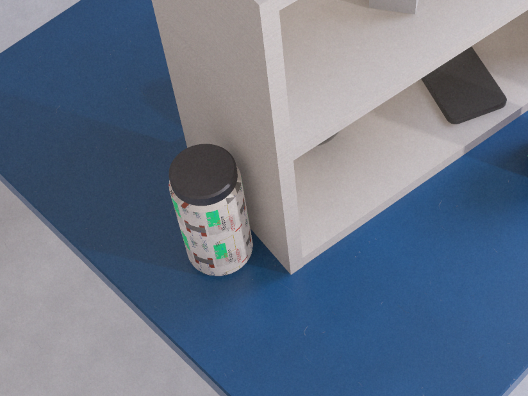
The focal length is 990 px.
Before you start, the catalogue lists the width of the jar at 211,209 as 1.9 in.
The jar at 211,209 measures 1.9 in across.
